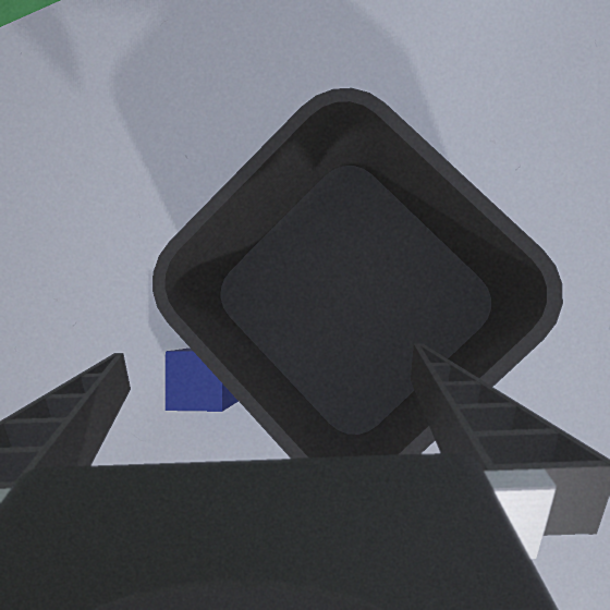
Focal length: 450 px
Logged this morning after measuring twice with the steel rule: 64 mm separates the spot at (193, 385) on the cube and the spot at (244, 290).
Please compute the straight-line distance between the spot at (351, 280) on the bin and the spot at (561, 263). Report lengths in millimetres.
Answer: 117 mm
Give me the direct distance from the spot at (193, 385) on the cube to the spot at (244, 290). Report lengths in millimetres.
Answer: 64 mm
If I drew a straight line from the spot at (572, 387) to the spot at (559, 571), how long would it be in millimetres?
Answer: It comes to 100 mm.
